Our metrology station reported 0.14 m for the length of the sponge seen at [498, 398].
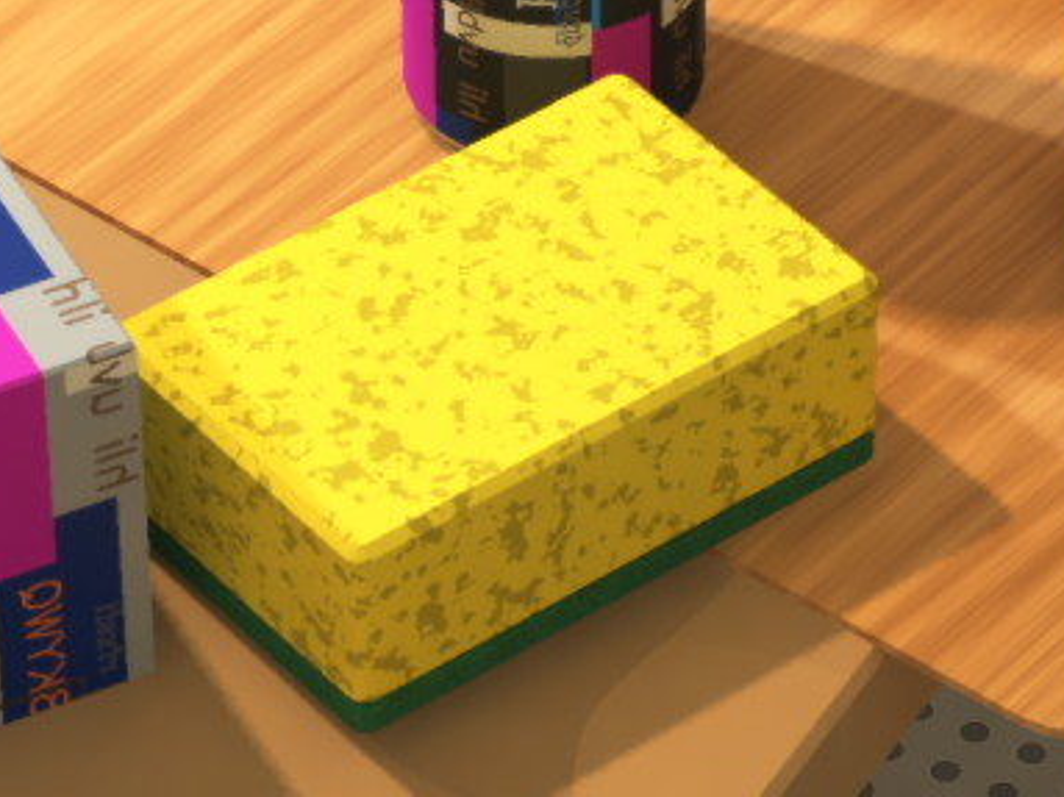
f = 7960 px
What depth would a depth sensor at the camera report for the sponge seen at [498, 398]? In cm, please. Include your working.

True span ≈ 14.0 cm (as stated)
Edge pixels: (177, 566), (806, 223)
Span in pixels = √((806 - 177)² + (566 - 223)²) = 716 px
Distance = focal length · true span / span in pixels = 7960 · 14.0 / 716 = 155.6 cm
